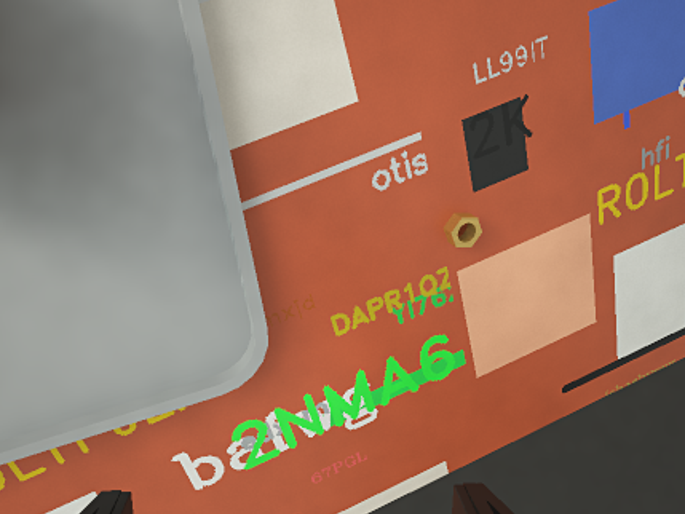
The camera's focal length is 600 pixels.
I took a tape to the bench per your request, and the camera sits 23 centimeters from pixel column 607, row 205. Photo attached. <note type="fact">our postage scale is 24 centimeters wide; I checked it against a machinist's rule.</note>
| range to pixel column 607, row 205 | 23 centimeters |
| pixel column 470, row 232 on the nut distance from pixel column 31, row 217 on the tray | 14 centimeters |
